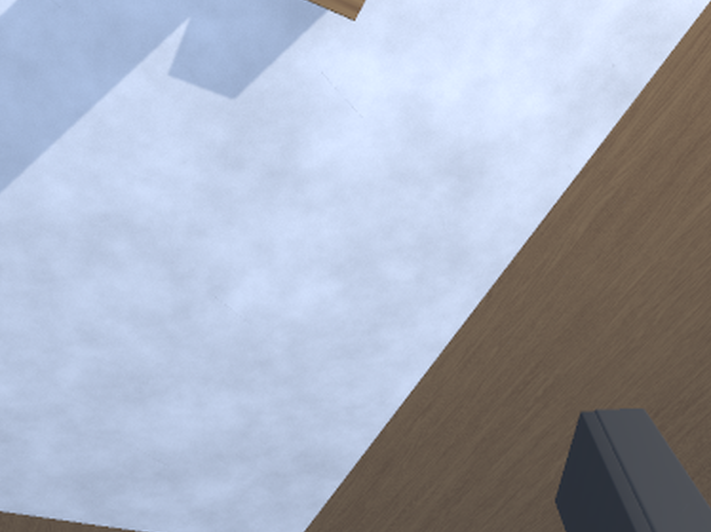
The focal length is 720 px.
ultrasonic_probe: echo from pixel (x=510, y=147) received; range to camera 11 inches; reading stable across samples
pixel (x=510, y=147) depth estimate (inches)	11
